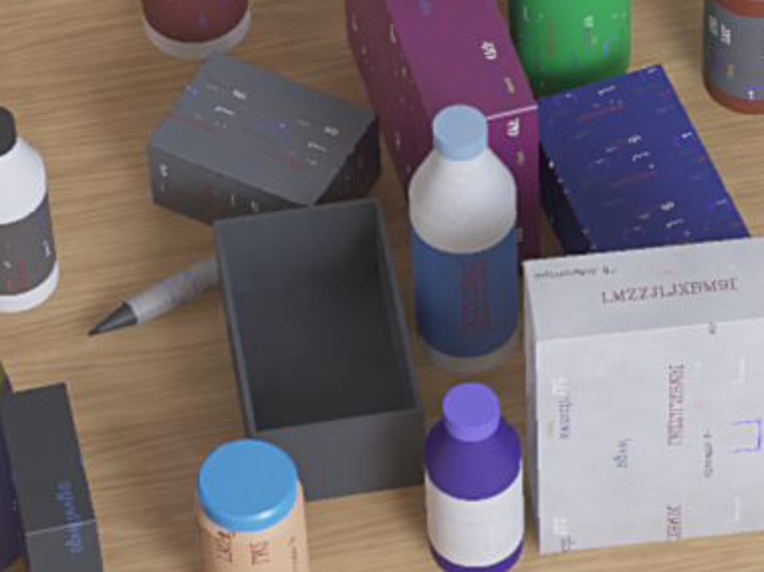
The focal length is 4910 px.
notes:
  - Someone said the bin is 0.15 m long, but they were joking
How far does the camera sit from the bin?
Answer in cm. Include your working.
Physical size ~ 17.4 cm
Edge pixels: (297, 210), (346, 494)
Size in the image = sqrt((346 - 297)**2 + (494 - 210)**2) = 288 px
Distance = focal length * physical size / size in the image = 4910 * 17.4 / 288 = 296.6 cm
